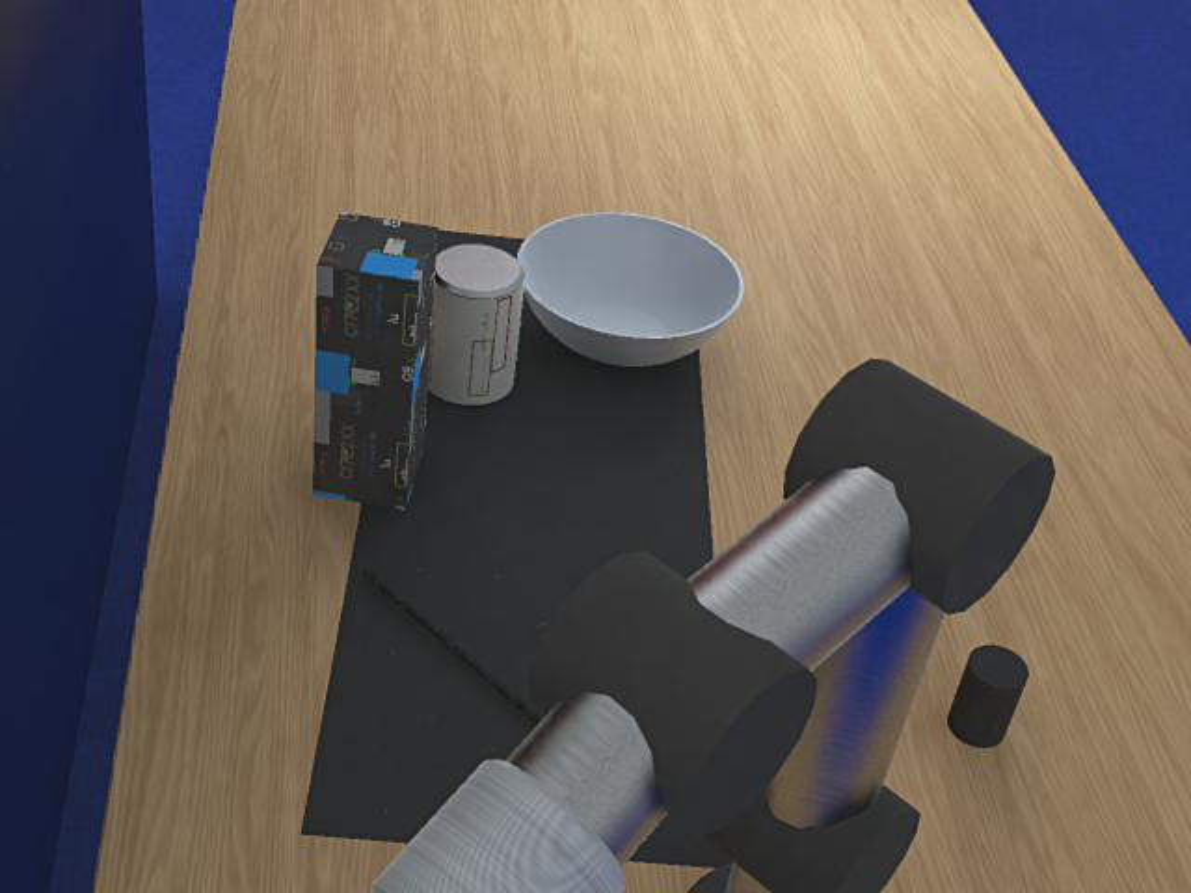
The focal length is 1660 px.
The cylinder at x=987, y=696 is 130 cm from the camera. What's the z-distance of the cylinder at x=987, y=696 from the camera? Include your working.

Distance ≈ 130.0 cm (given)
Answer: 130.0 cm
